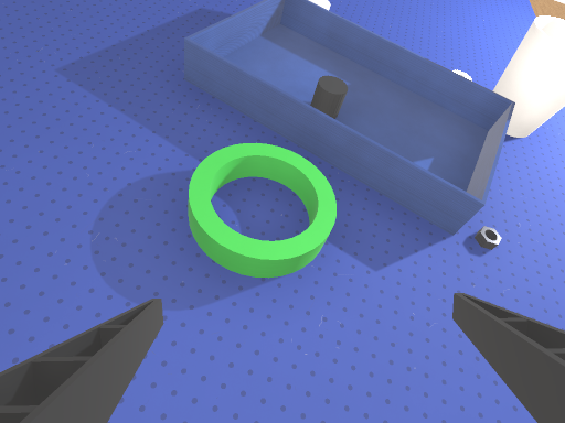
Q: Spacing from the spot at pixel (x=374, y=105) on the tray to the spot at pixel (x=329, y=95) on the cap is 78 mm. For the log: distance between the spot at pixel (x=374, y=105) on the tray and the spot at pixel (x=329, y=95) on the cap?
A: 78 mm
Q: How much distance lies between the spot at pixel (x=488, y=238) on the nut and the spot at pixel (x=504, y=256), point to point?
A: Approximately 22 mm
